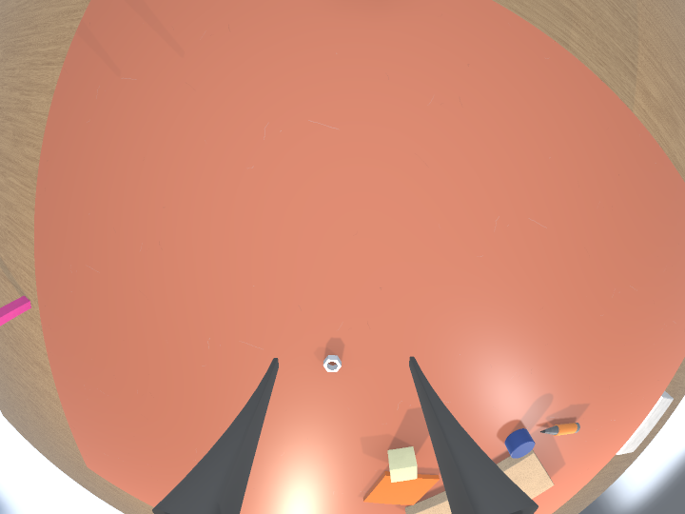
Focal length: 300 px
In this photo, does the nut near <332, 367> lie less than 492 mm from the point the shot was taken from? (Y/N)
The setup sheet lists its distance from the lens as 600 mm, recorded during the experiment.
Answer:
N
